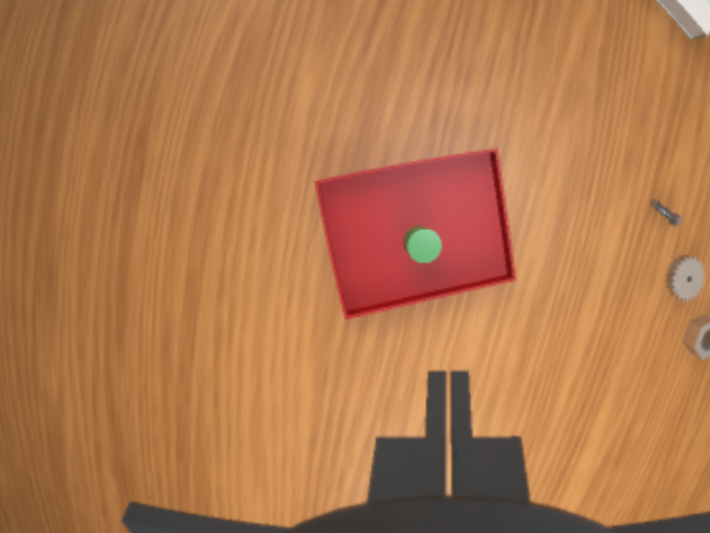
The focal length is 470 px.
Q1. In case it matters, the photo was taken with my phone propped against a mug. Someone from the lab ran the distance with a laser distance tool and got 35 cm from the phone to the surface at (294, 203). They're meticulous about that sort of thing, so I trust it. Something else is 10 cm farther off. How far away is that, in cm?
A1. 45

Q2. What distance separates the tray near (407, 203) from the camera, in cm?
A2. 35

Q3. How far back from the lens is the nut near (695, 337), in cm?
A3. 37

